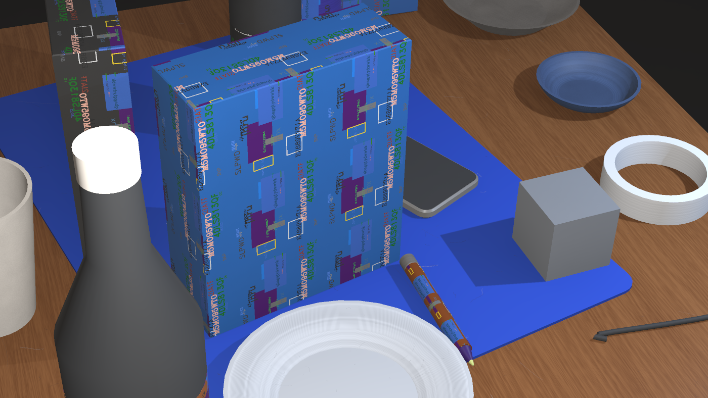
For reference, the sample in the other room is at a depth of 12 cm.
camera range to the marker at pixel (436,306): 89 cm
